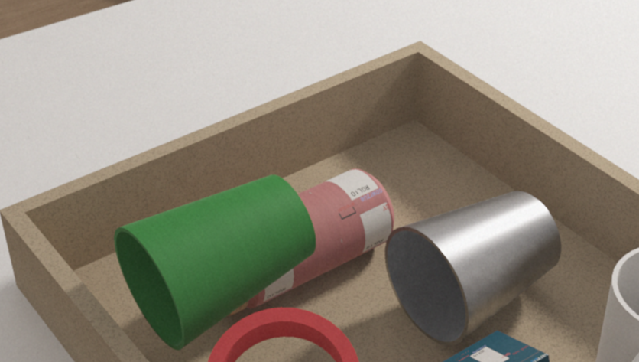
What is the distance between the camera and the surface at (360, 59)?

Around 45 in.

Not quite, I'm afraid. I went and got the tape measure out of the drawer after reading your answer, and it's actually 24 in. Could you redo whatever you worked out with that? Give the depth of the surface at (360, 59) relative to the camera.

24 in.

